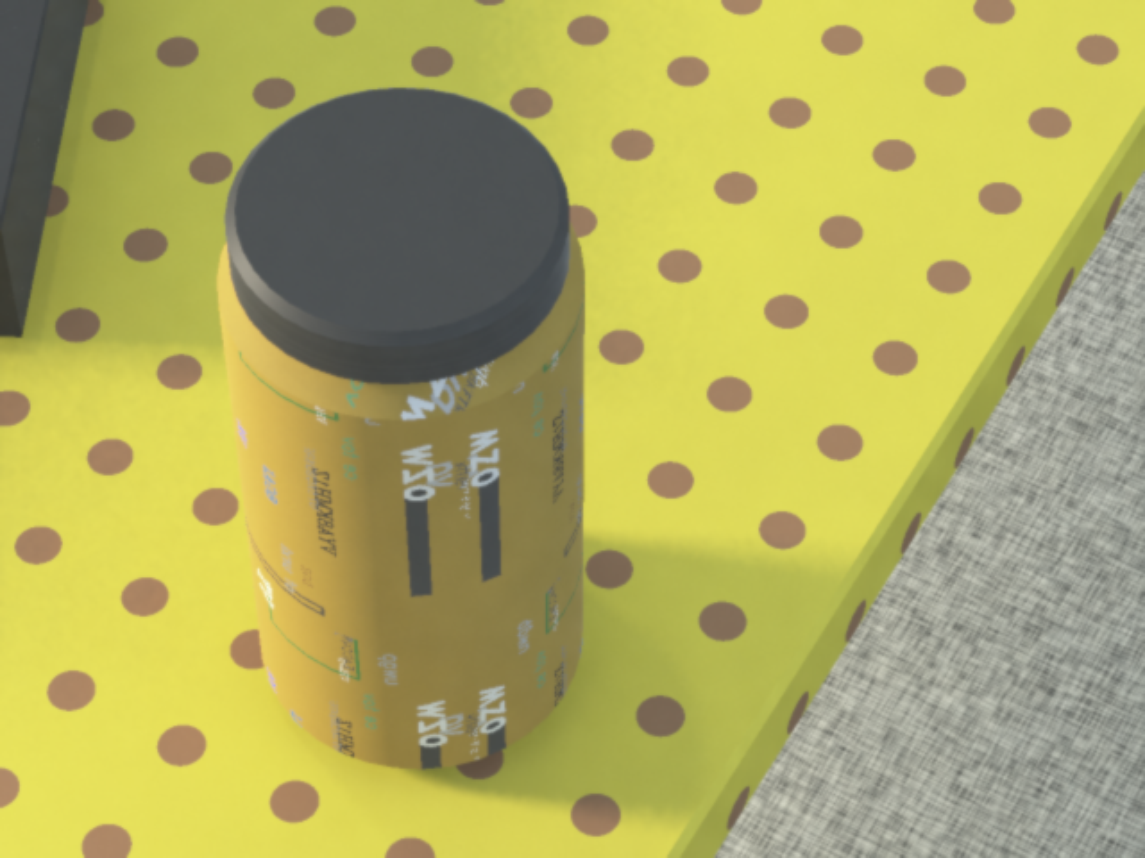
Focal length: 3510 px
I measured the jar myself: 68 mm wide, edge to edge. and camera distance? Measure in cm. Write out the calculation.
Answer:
Physical size = 6.8 cm (your figure)
Opposite edges: (235, 428), (582, 428)
Size in pixels = 582 − 235 = 347 px
Depth = focal length × physical size ÷ size in pixels = 3510 × 6.8 ÷ 347 = 68.8 cm
